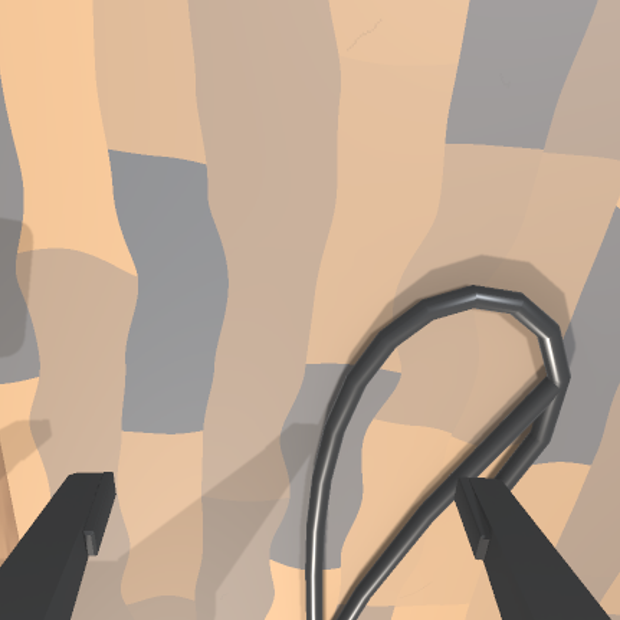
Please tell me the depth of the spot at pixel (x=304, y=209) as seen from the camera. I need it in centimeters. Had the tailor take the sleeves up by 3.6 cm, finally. 16.9 cm
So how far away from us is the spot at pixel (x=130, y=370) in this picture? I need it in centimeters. 19.1 cm
